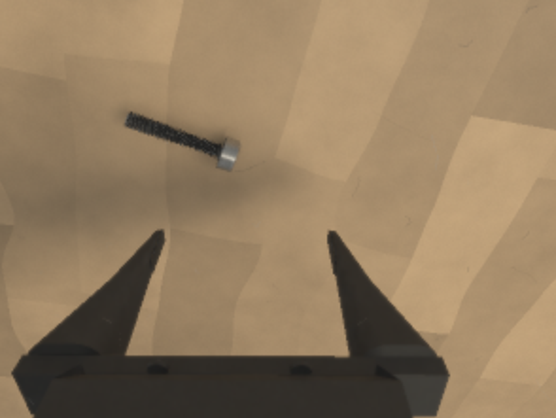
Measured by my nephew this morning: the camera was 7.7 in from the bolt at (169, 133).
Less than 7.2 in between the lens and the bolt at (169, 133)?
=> no
